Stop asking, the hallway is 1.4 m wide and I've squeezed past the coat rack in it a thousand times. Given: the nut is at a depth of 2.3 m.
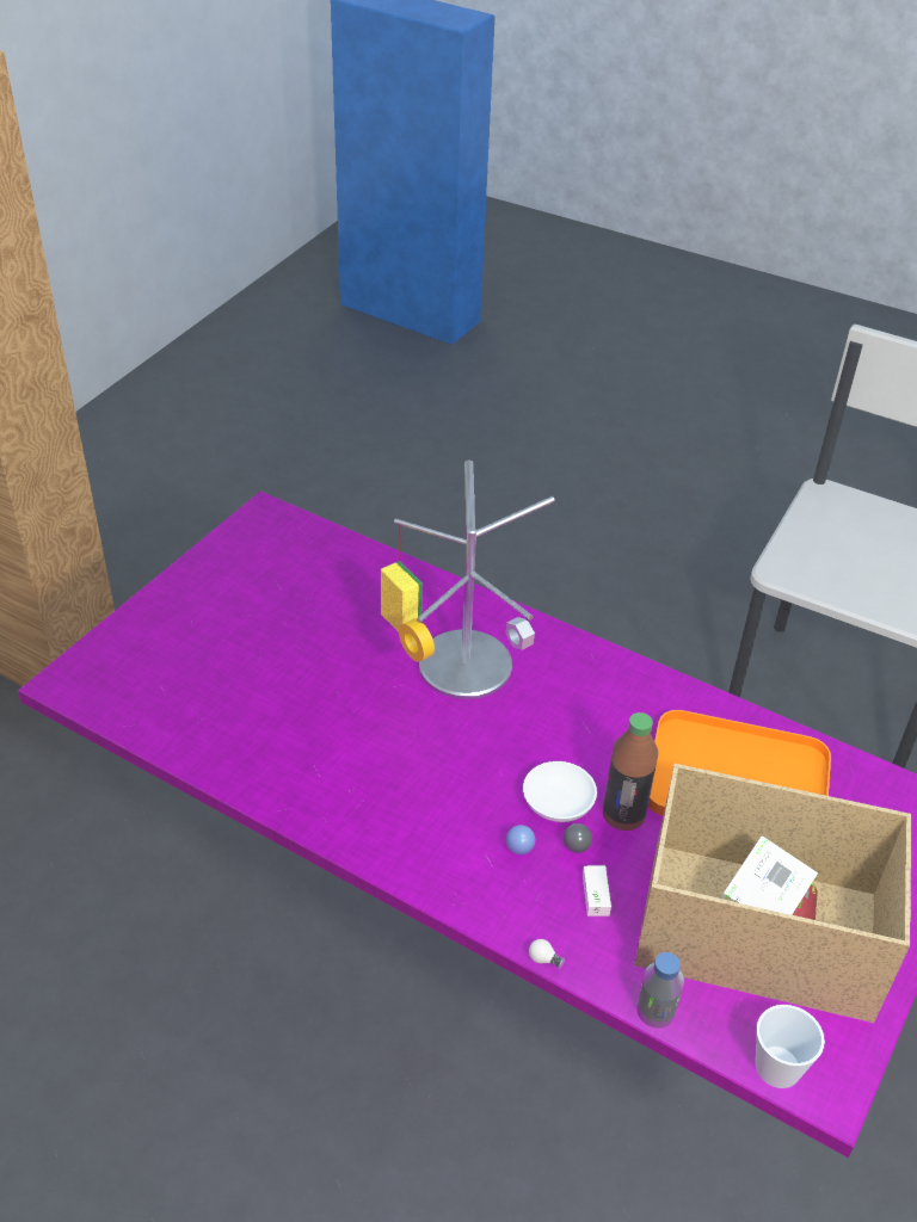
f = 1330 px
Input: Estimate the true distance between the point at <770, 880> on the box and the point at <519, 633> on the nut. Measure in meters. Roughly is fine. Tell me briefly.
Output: Straight line: 0.6 m.
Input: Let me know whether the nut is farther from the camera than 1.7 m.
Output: Yes.
